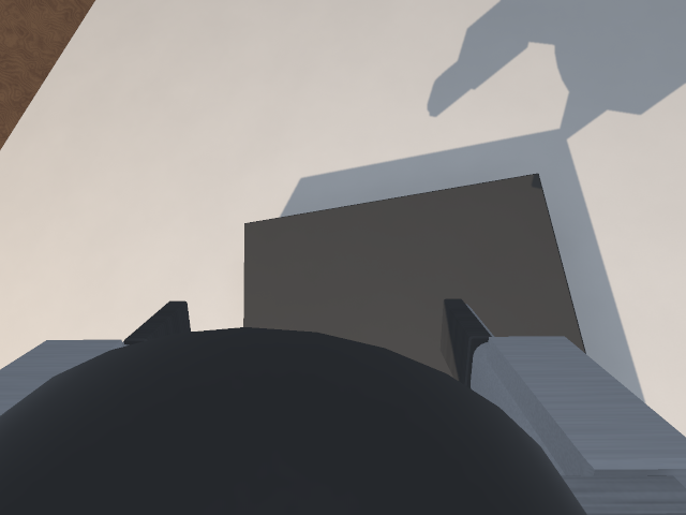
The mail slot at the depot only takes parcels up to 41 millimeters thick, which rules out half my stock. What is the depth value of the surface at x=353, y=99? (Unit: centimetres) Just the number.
29.4
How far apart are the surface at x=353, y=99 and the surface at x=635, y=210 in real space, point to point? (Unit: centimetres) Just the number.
20.6
